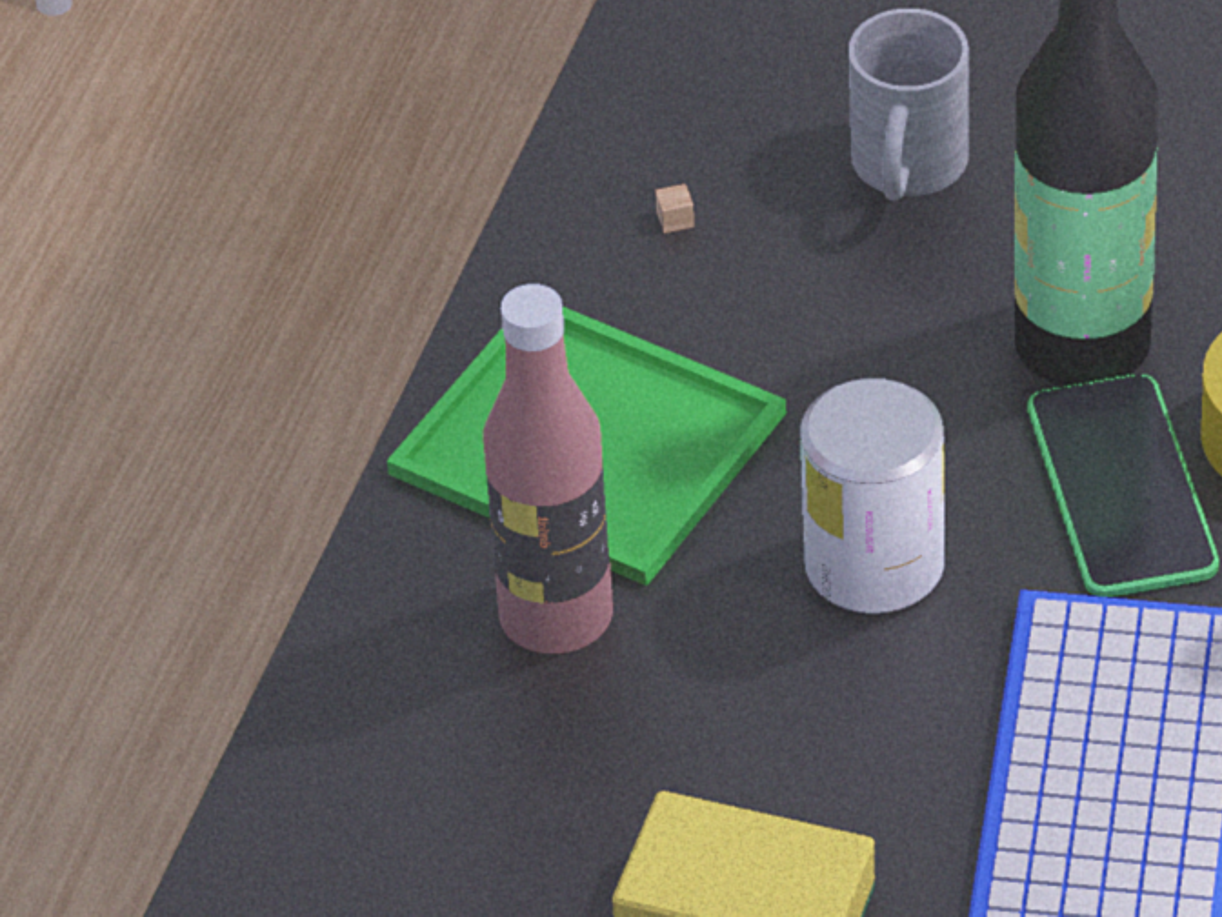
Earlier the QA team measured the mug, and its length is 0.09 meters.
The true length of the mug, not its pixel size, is 0.09 meters.
